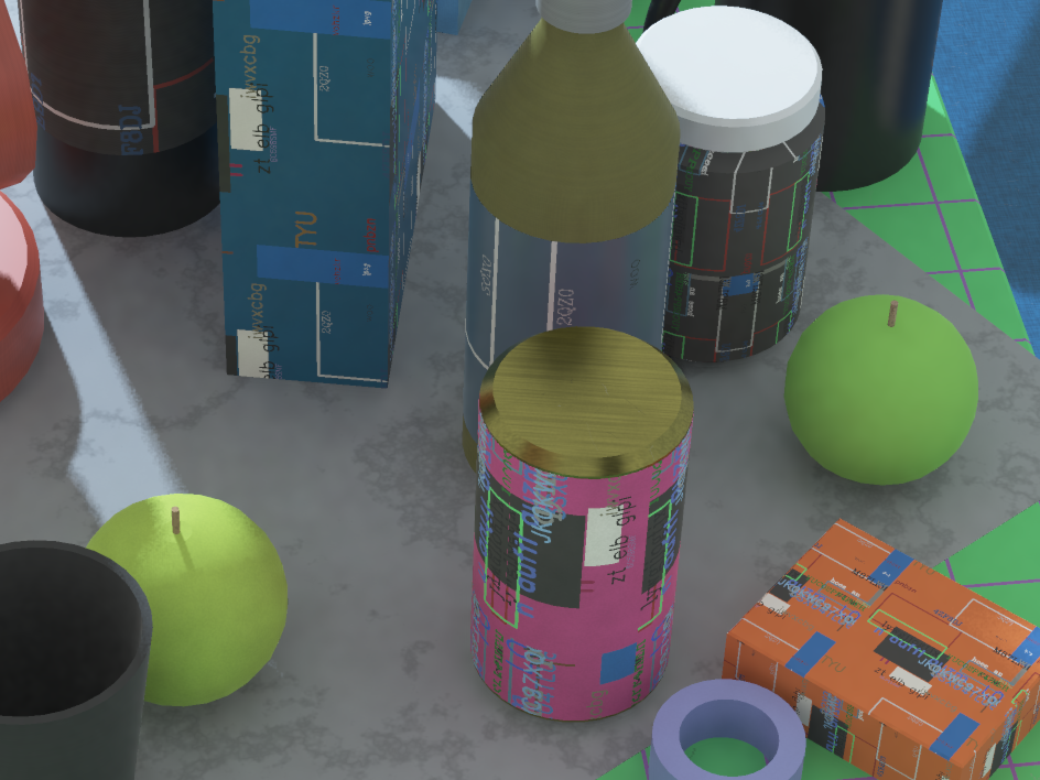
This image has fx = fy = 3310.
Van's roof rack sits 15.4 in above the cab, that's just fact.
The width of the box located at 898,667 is 3.7 in.
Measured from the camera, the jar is 44.6 in away.
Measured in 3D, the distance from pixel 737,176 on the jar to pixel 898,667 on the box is 7.2 in.
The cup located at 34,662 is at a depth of 40.6 in.
